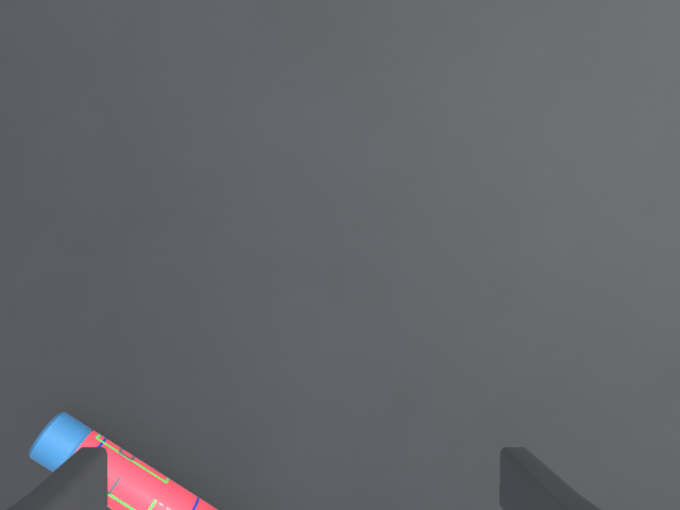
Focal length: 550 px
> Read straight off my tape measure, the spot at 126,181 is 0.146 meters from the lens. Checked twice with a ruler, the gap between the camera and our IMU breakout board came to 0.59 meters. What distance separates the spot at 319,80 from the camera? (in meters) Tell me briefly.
It's 0.144 meters away.
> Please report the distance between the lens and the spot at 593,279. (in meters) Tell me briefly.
The camera is 0.153 meters from the spot at 593,279.
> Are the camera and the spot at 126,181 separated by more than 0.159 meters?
nope
